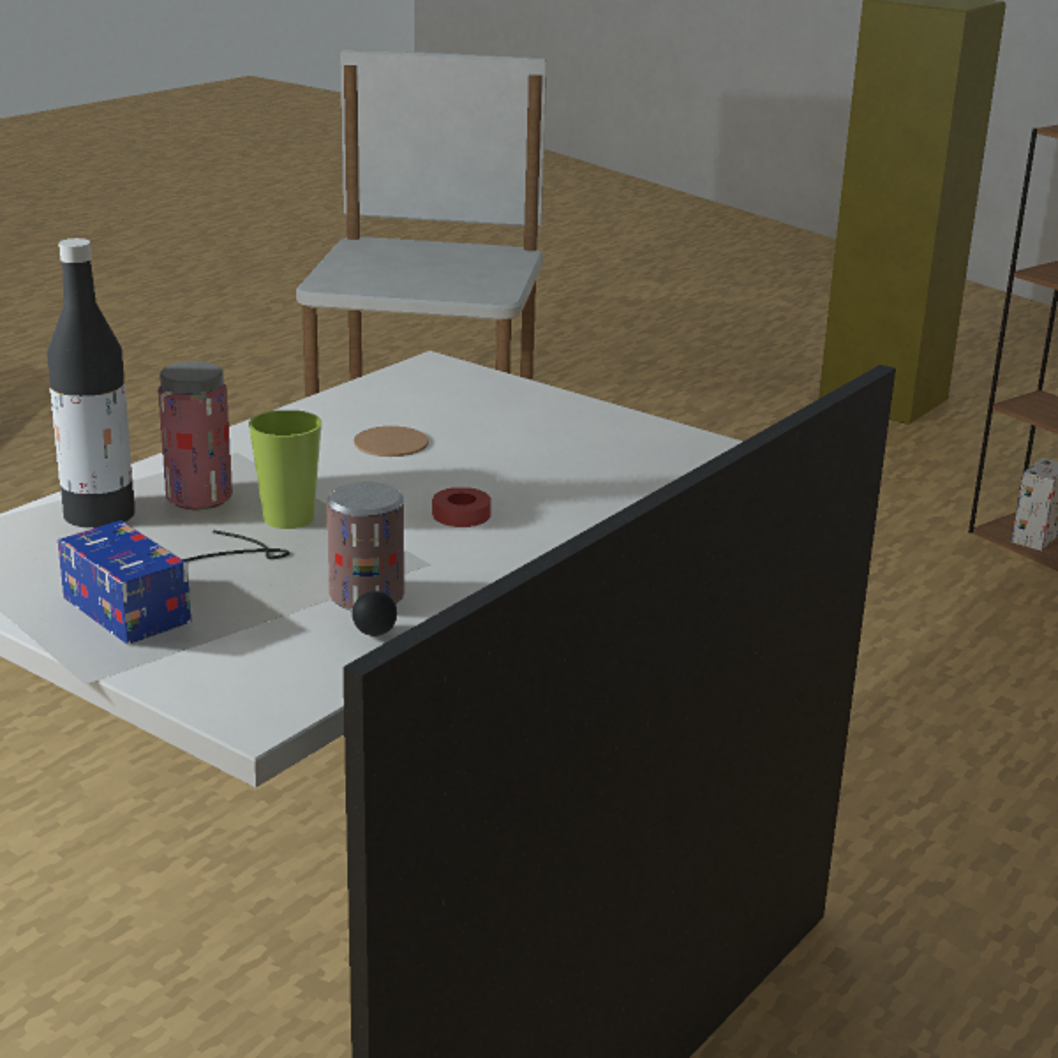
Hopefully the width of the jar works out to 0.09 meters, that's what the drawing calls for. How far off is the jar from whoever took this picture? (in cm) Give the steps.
True size ≈ 6.9 cm
Endpoints: (162, 437), (227, 433)
Size in pixels = √((227 - 162)² + (437 - 433)²) = 65 px
Focal length ≈ 1640 px
Depth = focal length × true size / size in pixels = 1640 × 6.9 / 65 = 174.1 cm
